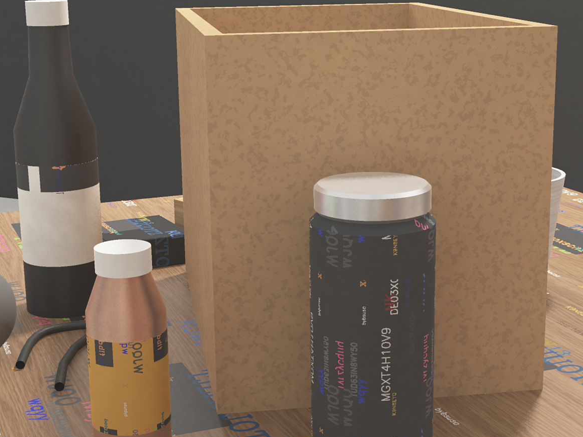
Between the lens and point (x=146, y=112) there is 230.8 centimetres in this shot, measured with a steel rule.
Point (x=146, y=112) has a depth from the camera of 230.8 centimetres.
